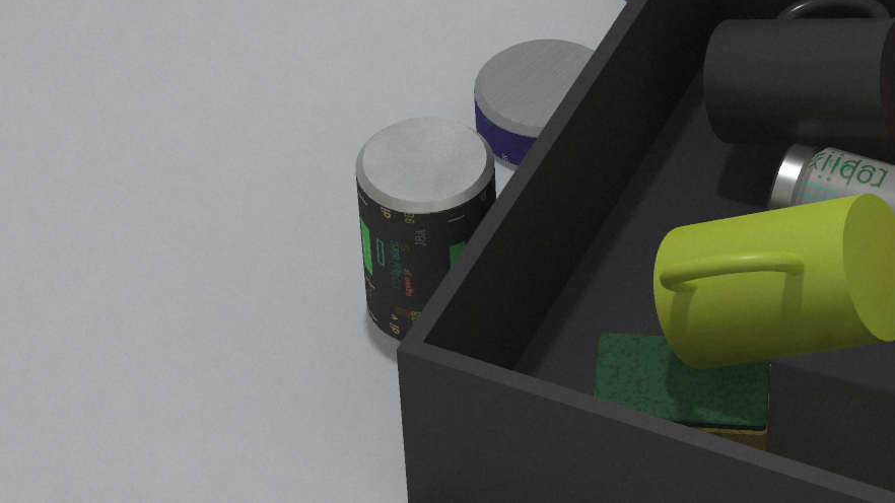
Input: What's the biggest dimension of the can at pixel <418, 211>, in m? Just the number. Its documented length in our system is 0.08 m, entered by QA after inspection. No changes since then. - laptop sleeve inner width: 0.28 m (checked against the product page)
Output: 0.08
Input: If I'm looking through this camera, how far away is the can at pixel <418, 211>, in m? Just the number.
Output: 1.34
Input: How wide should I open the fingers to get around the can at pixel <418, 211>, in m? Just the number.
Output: 0.06
